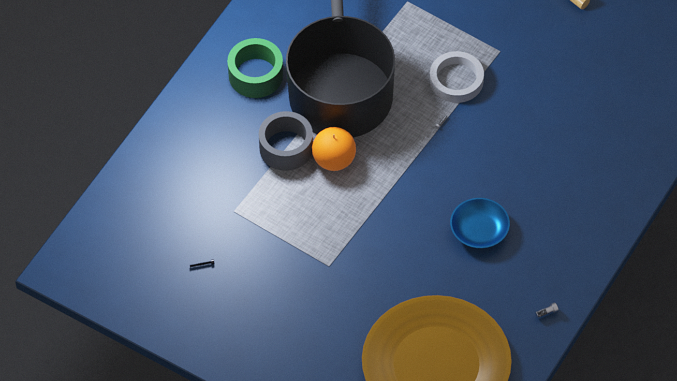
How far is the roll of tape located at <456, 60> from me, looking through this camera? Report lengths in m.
approx. 5.54m
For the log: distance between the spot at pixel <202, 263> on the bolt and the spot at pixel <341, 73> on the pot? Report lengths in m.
approx. 0.48m
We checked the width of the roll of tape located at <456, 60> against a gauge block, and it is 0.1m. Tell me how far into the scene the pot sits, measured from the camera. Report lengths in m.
approx. 5.6m
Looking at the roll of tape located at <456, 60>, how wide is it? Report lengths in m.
0.1m
